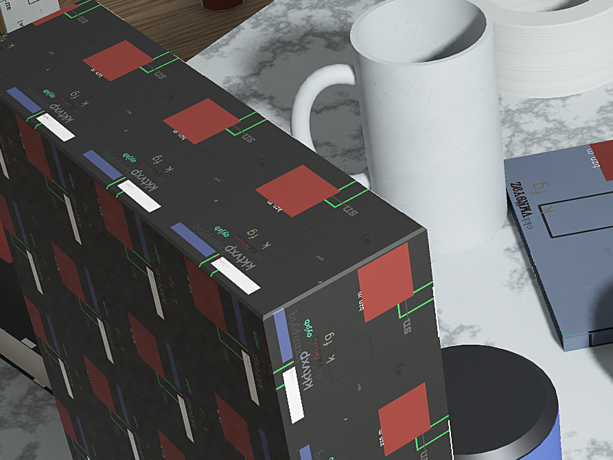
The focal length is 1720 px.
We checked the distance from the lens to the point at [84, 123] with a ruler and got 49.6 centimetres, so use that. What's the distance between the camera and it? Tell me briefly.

49.6 centimetres.

